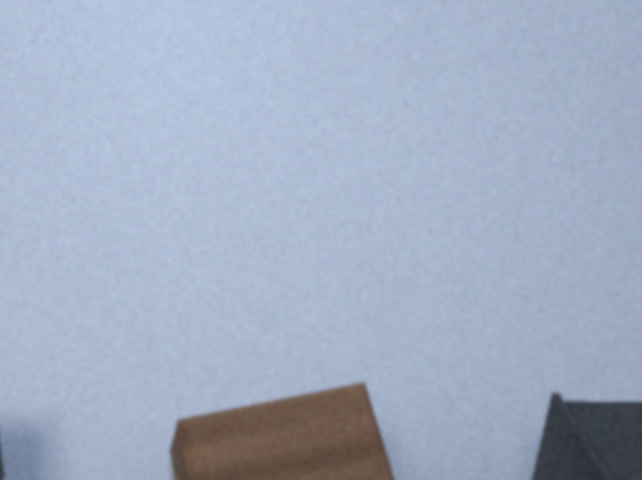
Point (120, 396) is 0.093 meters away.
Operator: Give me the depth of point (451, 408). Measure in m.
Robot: The camera sees point (451, 408) at a depth of 0.103 meters.
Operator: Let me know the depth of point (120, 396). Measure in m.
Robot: Seen from the camera, point (120, 396) lies at a depth of 0.093 meters.
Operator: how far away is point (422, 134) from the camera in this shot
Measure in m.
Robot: The depth of point (422, 134) is 0.122 meters.
